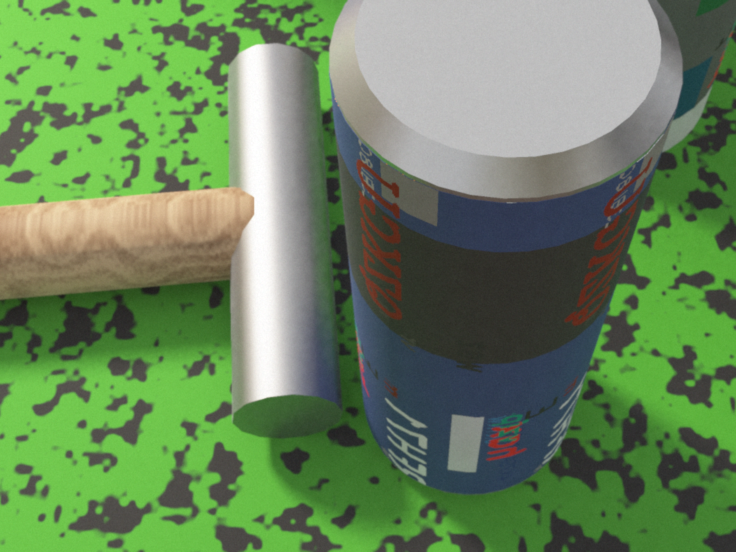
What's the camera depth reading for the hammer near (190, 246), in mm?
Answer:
The hammer near (190, 246) sits about 267 millimetres away.
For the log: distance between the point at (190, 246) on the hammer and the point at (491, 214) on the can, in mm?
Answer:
Around 138 millimetres.
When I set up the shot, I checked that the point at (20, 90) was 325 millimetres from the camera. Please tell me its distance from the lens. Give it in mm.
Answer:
325 millimetres from the camera.
